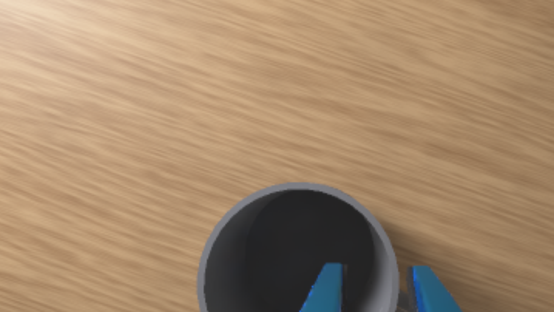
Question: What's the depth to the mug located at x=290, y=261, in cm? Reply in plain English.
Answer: Approximately 32cm.

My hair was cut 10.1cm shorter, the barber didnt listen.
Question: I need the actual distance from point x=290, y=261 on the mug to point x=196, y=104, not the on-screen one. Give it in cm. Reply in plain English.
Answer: About 11.7cm.

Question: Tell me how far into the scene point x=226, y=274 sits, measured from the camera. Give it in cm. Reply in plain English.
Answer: Roughly 26.8cm from the viewpoint.

